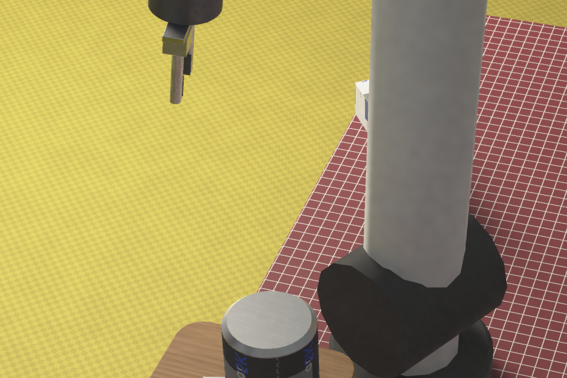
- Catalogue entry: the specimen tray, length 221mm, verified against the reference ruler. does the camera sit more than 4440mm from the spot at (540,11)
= no
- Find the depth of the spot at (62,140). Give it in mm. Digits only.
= 3238
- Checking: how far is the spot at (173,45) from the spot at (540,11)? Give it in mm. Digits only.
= 2309
